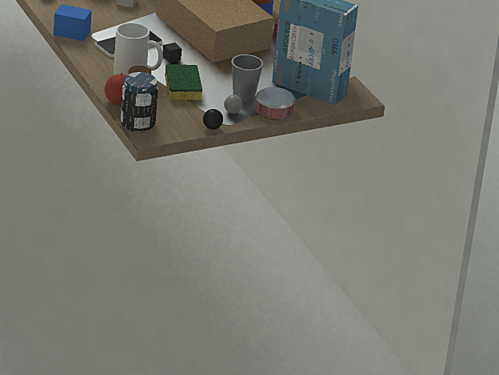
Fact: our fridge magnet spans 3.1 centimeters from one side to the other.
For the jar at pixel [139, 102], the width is 7 centimeters.
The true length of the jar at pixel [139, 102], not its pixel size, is 12 centimeters.
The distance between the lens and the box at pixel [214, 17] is 427 centimeters.
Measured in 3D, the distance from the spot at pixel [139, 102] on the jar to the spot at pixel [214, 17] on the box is 41 centimeters.
